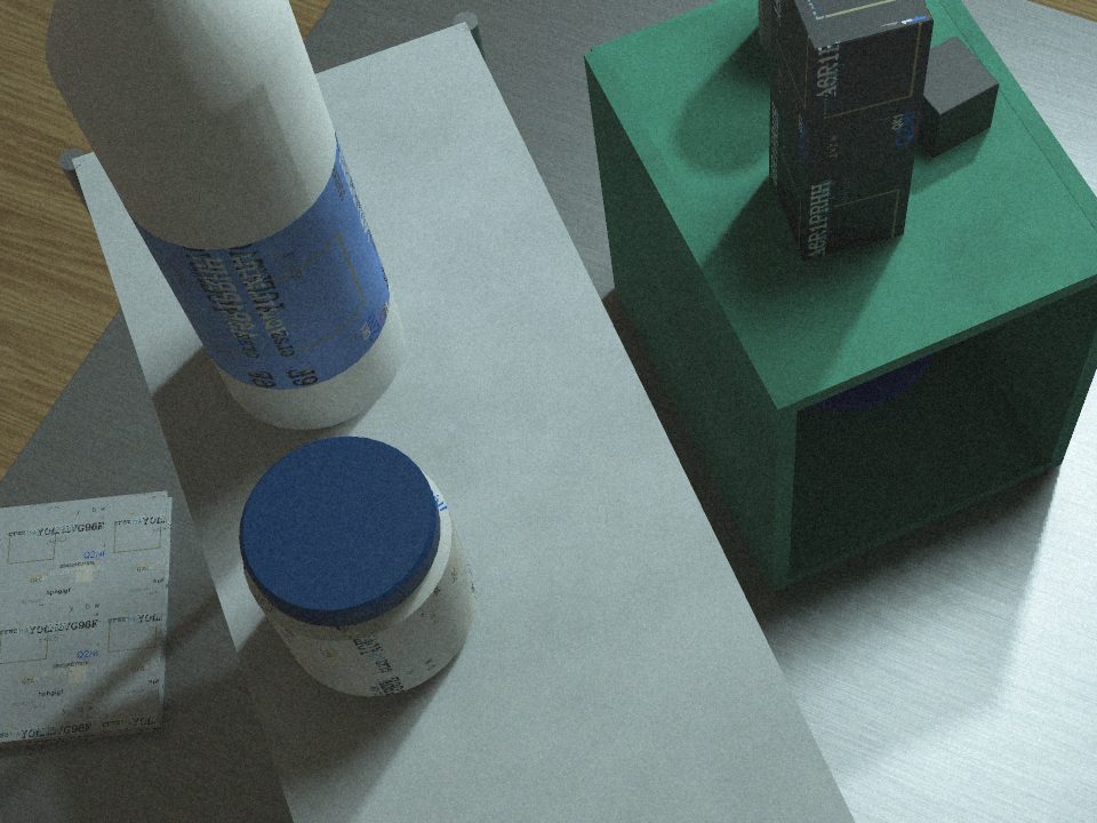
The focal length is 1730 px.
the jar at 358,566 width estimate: 83 millimeters
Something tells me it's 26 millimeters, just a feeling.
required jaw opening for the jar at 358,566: 83 millimeters
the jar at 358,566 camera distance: 674 millimeters
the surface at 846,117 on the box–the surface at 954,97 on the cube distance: 146 millimeters
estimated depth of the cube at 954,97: 1072 millimeters
